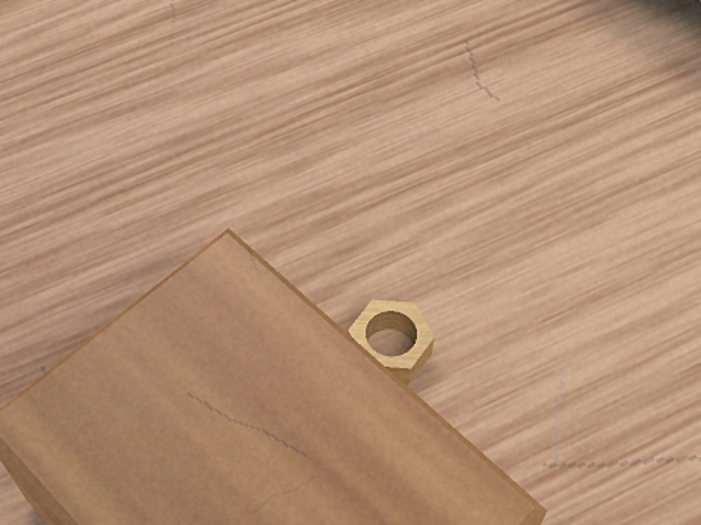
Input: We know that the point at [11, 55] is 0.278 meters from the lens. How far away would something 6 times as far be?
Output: 1.668 meters.
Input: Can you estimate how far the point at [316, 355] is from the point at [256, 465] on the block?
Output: Around 0.022 meters.
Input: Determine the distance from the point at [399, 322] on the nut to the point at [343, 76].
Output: Around 0.071 meters.
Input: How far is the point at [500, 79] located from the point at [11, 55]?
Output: Around 0.119 meters.
